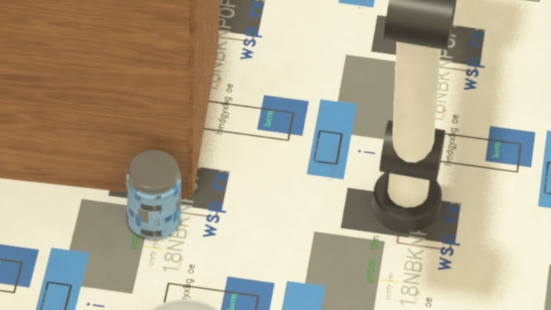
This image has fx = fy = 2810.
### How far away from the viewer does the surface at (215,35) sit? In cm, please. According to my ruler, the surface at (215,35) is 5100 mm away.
510 cm

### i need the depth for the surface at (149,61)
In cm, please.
~469 cm

